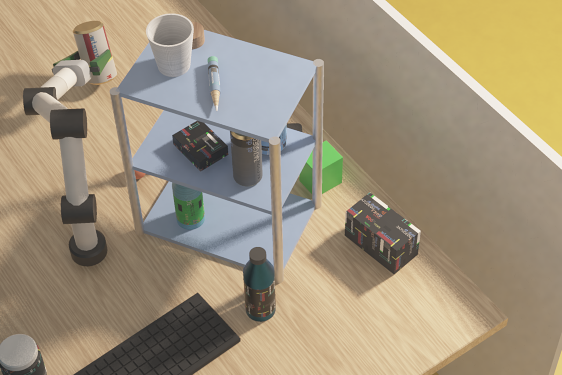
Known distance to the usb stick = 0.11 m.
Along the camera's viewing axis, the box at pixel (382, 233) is 2.24 m out.
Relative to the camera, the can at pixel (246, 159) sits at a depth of 2.09 m.
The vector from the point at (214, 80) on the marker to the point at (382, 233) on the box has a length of 0.46 m.
